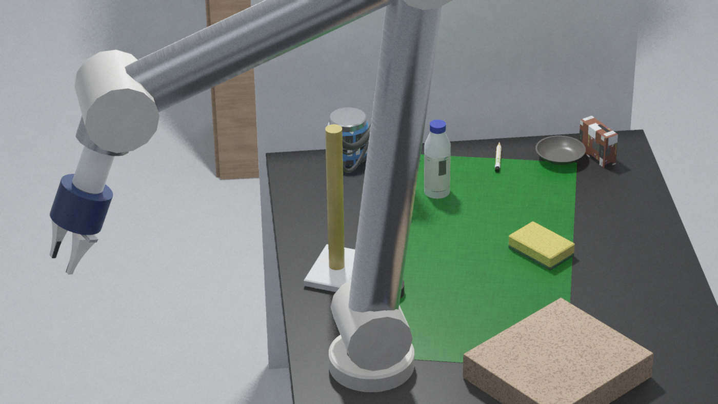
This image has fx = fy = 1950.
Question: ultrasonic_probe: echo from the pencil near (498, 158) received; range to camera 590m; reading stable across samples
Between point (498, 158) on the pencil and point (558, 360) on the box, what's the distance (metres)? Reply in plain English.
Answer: approx 0.69m

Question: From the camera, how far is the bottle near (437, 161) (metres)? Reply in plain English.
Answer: Somewhere near 3.62m.

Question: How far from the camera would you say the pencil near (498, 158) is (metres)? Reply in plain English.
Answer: About 3.76m, going by the photo. Is 590m a typo?

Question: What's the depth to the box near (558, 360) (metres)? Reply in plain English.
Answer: About 3.17m from the camera.

